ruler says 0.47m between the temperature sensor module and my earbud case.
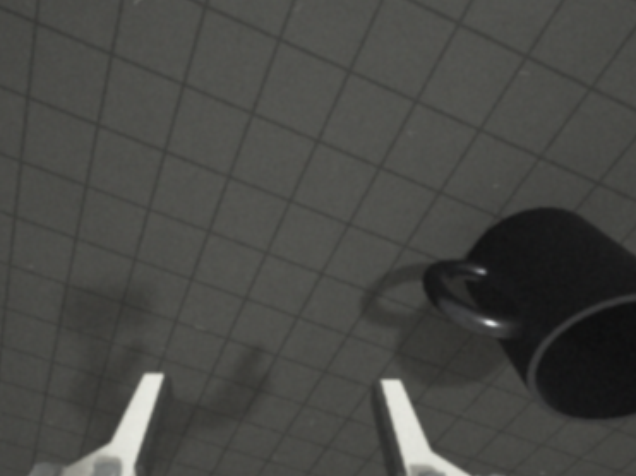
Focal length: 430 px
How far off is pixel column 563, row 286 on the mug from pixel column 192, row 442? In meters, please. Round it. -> approx. 0.27m
